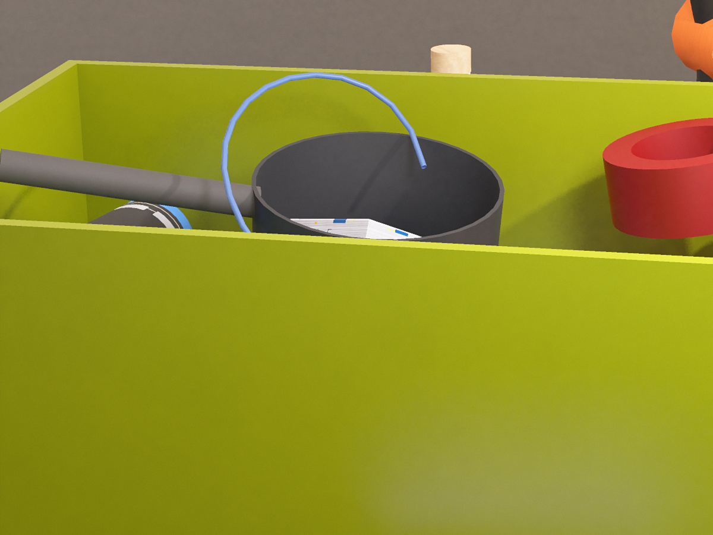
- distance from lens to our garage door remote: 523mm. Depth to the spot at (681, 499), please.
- ~1157mm.
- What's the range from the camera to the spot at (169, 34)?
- ~2691mm.
